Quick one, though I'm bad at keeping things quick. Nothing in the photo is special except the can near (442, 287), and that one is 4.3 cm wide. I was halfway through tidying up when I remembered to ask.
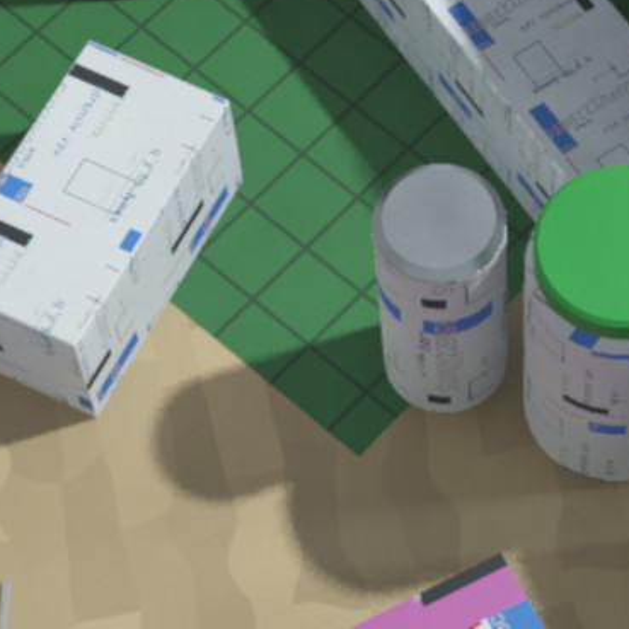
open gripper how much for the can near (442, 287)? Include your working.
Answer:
True size: about 4.3 cm (given)
Answer: 4.3 cm
